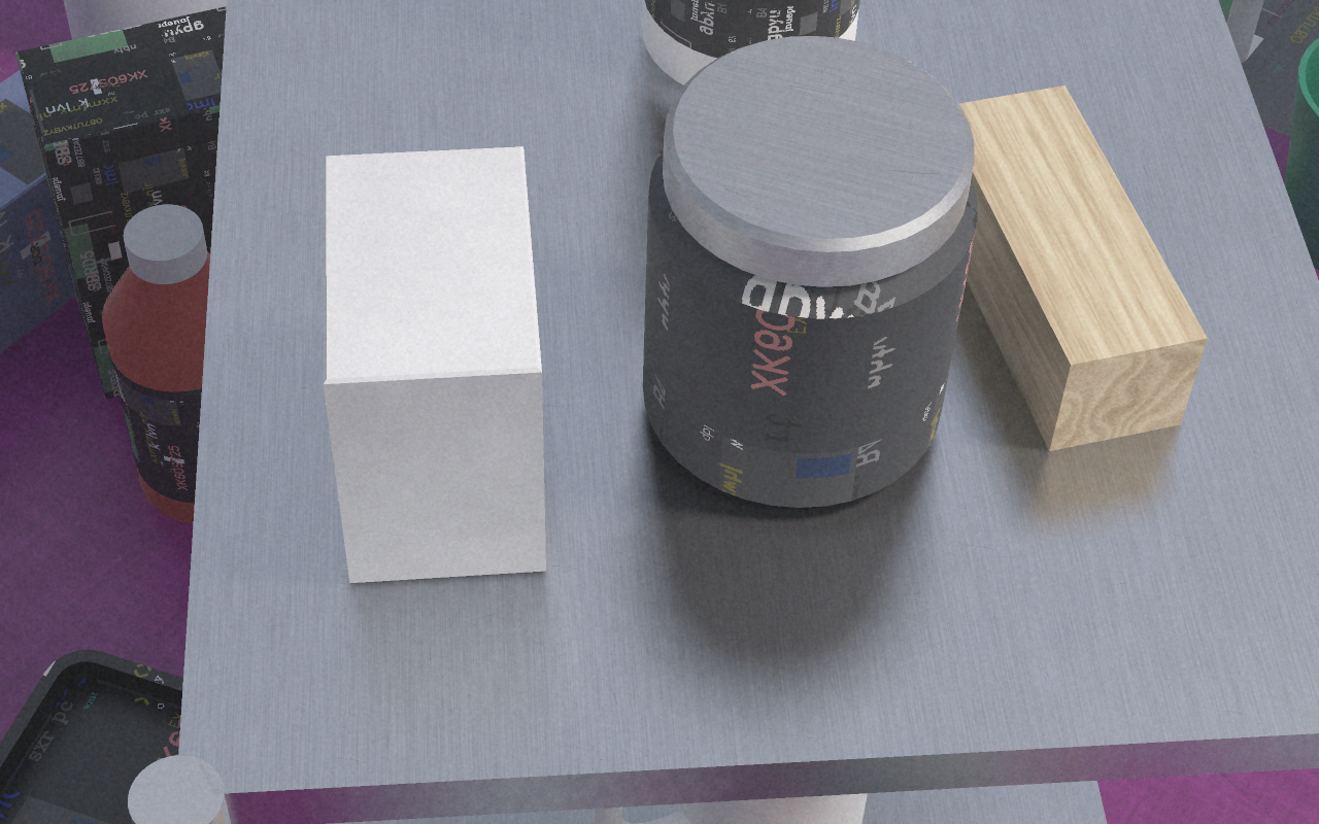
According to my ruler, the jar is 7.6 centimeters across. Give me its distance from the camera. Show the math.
Actual size: about 7.6 cm (as stated)
Opposite edges: (647, 242), (961, 300)
Apparent size = sqrt((961 - 647)^2 + (300 - 242)^2) = 319 px
Focal length: about 2300 px
Distance from the camera = focal length * actual size / apparent size = 2300 * 7.6 / 319 = 54.8 cm
